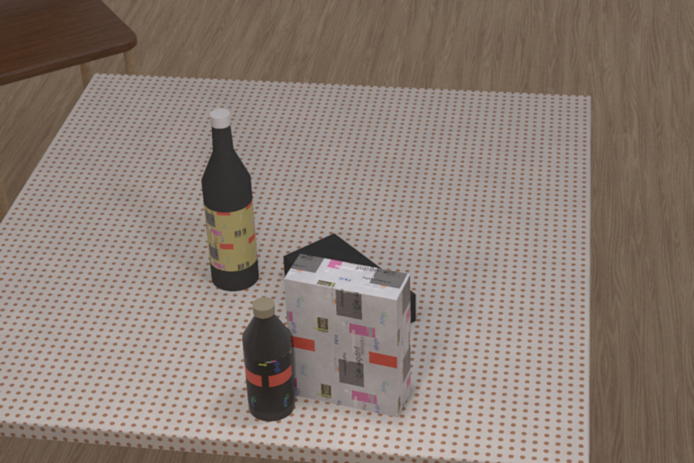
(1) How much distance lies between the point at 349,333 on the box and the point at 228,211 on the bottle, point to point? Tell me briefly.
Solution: Approximately 0.33 m.
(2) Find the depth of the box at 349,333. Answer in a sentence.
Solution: I'd estimate 1.84 m.
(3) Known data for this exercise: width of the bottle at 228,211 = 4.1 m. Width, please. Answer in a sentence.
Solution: It looks closer to 0.08 m, so I'd double-check that 4.1 m.
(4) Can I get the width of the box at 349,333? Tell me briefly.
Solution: Around 0.16 m, I'd say.
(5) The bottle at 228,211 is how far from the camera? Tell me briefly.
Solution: 2.06 m or so.
